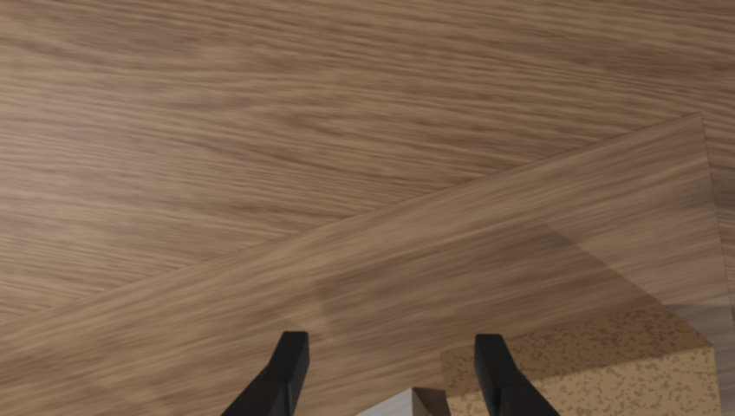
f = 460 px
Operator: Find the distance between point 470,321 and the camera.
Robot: 10.6 inches
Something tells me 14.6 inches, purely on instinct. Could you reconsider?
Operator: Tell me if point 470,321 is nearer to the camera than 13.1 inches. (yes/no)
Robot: yes
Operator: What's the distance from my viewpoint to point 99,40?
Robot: 9.5 inches
